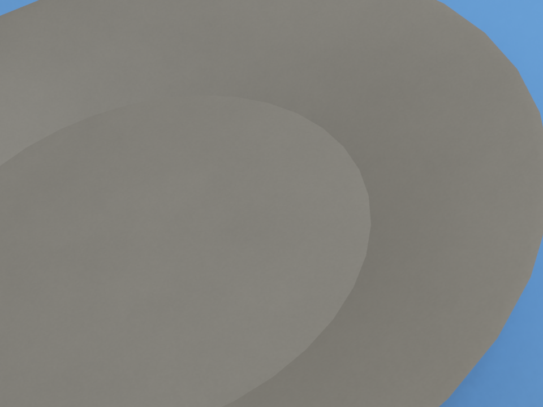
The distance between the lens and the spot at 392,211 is 37 cm.
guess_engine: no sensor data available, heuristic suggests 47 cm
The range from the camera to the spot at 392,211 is 37 cm.
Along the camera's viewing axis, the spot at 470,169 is 36 cm out.
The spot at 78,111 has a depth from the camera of 43 cm.
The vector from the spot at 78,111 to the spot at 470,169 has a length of 12 cm.
